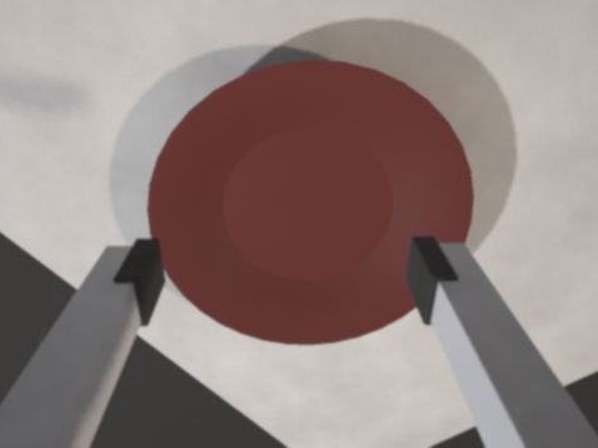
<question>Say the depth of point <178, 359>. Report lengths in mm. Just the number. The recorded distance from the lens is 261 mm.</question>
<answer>261</answer>
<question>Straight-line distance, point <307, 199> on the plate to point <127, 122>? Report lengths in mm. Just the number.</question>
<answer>86</answer>
